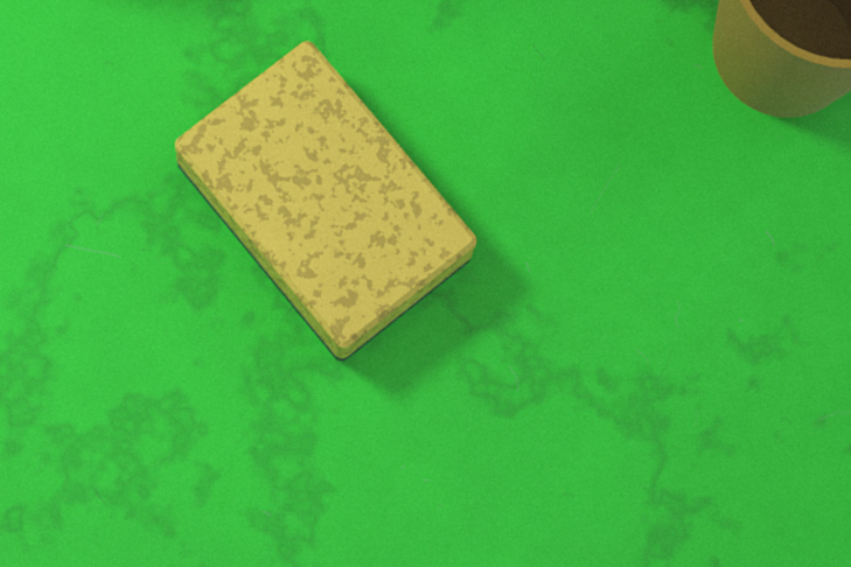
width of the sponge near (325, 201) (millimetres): 70
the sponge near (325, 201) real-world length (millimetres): 106
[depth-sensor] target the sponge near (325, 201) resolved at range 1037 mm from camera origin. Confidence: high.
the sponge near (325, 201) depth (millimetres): 1037
